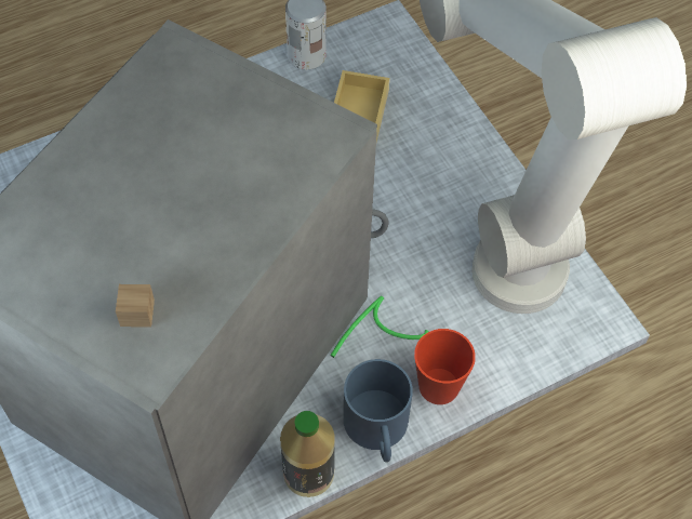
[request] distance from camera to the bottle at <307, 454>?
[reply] That's 1.46 metres.
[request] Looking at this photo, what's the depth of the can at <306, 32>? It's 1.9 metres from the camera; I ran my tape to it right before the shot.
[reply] Using the given value, 1.9 metres.
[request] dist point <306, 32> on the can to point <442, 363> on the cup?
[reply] Straight line: 0.6 metres.
